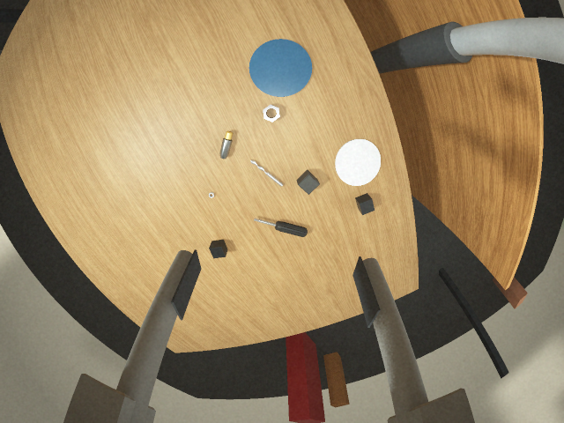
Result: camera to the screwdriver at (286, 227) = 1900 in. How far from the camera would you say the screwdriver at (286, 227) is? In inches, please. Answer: It looks closer to 16.8 in, so I'd double-check that 1900 in.
